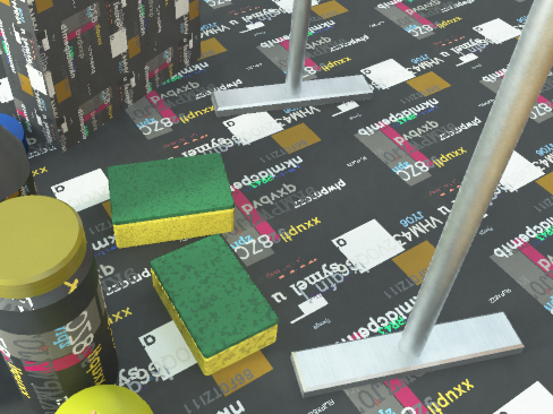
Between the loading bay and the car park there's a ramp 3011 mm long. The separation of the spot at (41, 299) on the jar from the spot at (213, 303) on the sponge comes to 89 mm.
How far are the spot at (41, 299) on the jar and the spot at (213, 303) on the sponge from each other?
It comes to 89 mm.

